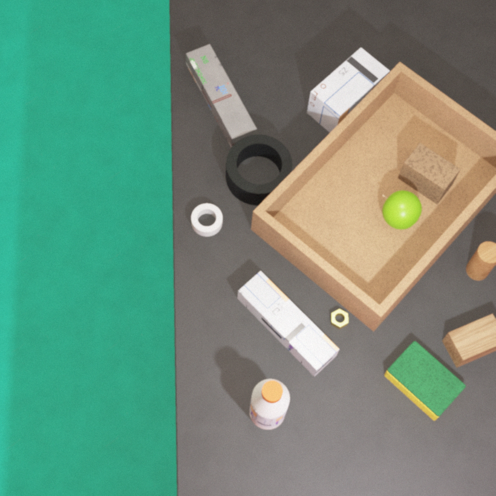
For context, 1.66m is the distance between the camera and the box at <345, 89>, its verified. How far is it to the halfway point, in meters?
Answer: Going by the figure you gave, it's 0.83m.
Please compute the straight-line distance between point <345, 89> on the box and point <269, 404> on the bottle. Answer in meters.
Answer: Straight line: 0.56m.
